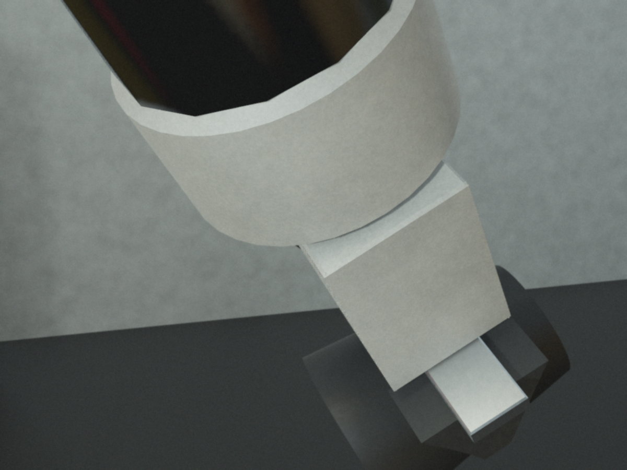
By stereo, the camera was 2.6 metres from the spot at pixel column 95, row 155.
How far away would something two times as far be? 5.2 metres.
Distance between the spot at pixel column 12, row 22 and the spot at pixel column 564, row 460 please ~2.018 metres.
